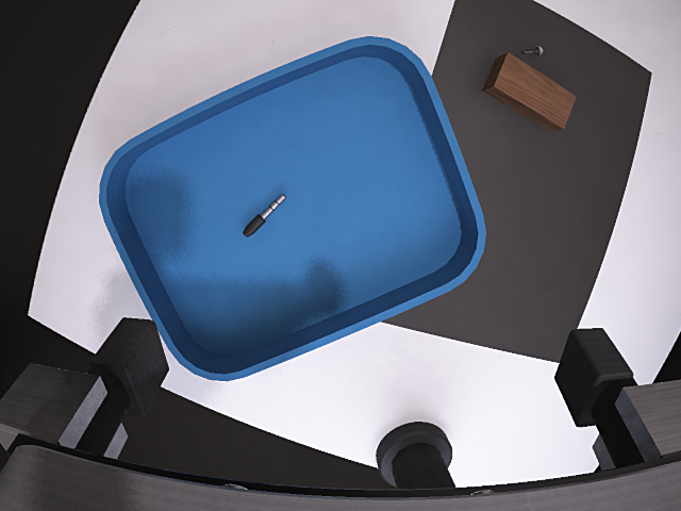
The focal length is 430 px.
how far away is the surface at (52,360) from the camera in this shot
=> 1284 mm
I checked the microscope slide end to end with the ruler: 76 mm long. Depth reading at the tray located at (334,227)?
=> 408 mm
